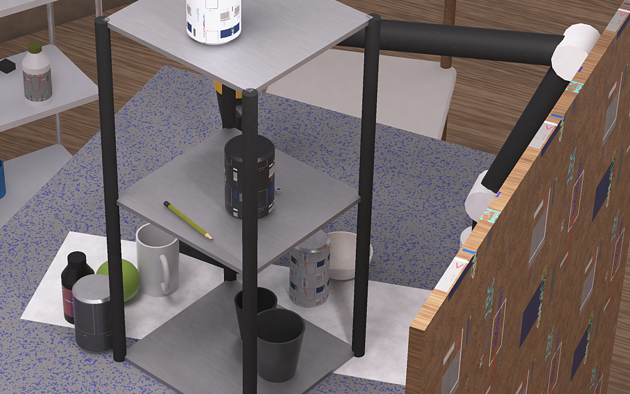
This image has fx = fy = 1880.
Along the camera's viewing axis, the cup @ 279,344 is 2.9 m out.
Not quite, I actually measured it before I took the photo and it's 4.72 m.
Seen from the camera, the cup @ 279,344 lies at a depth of 4.72 m.
